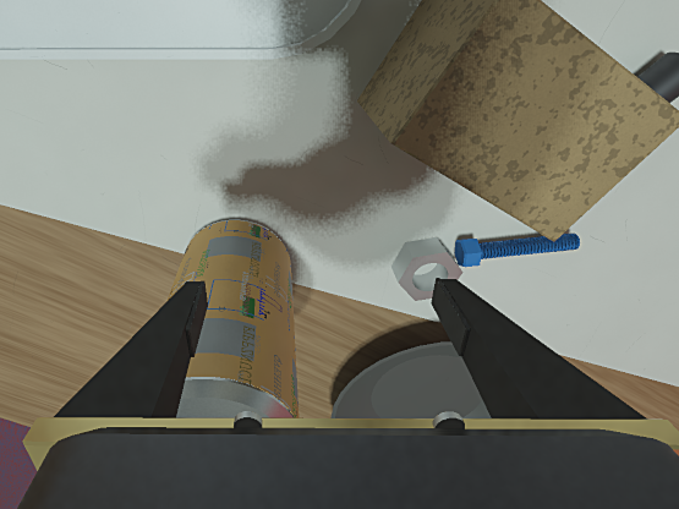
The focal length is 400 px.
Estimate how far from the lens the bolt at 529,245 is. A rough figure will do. 10 in
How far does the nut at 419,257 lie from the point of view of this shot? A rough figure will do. 9 in
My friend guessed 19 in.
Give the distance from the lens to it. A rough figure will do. 9 in
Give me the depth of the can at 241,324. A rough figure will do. 6 in
